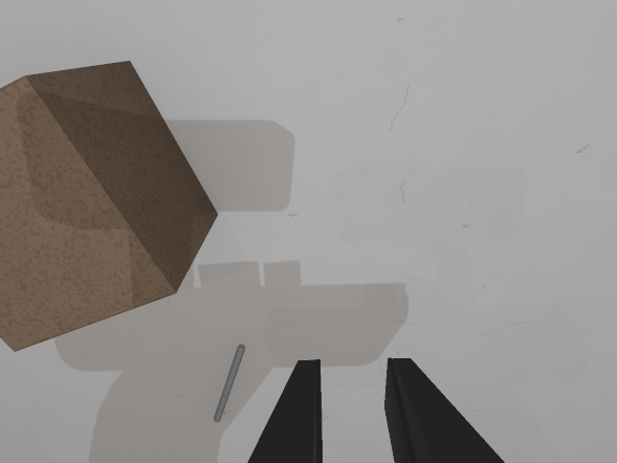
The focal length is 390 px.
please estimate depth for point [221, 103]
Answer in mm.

approximately 156 mm

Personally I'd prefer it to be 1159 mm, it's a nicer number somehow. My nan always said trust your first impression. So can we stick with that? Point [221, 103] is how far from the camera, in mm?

approximately 156 mm

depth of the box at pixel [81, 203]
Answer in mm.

approximately 110 mm

